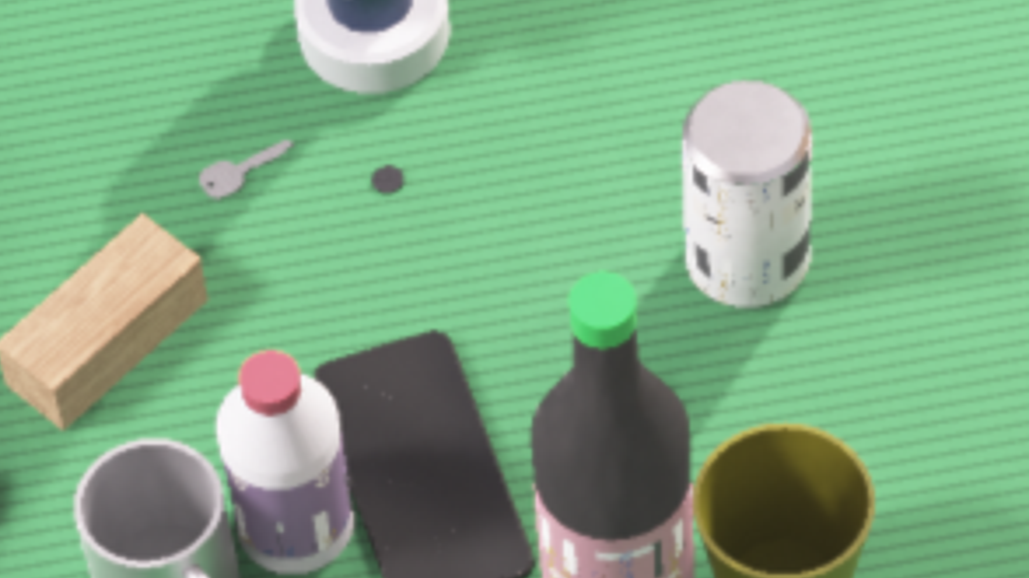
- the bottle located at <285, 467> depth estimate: 2.23 m.
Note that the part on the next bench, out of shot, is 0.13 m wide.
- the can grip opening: 0.06 m.
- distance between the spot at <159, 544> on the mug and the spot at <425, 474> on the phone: 0.14 m.
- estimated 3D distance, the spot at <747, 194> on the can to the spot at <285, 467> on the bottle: 0.28 m.
